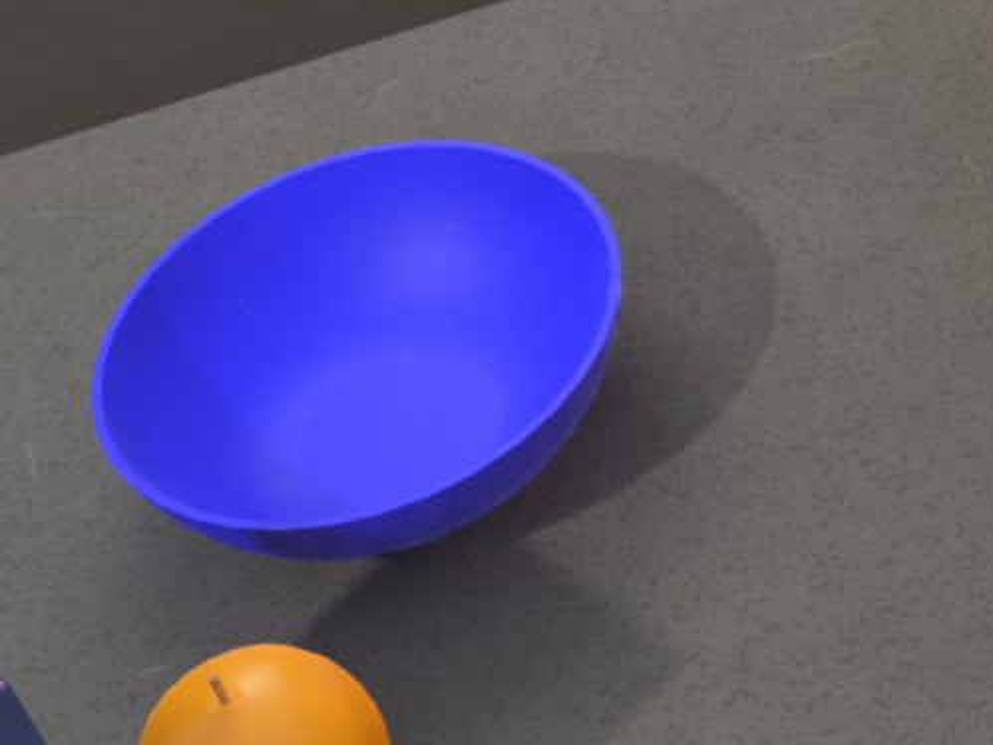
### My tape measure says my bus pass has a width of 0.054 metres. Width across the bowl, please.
0.162 metres

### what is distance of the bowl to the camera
0.836 metres

